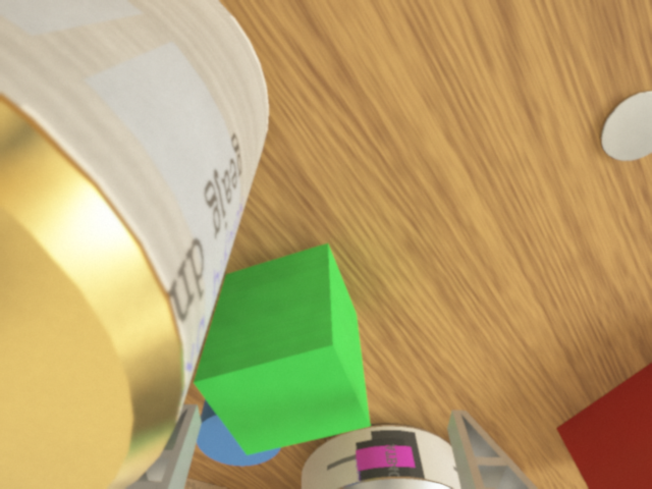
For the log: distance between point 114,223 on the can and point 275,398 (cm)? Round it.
10
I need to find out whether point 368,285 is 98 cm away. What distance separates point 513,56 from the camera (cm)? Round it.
13
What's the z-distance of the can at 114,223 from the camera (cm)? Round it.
4
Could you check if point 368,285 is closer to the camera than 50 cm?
Yes
